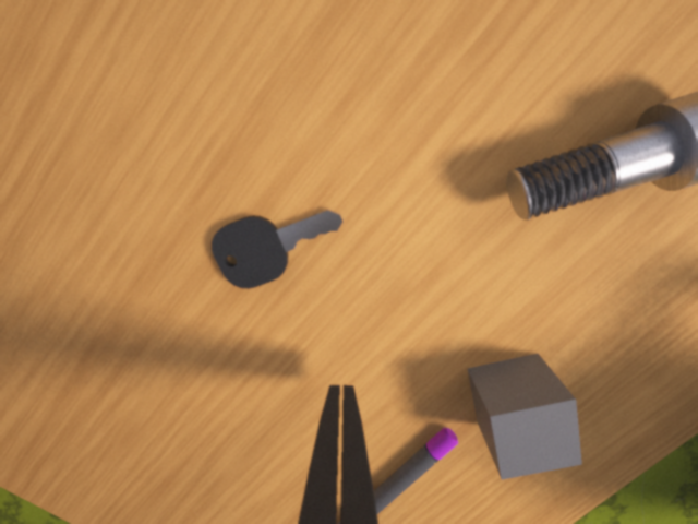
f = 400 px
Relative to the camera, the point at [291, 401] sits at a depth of 15.7cm.
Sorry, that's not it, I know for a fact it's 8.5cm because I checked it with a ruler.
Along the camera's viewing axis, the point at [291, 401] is 8.5cm out.
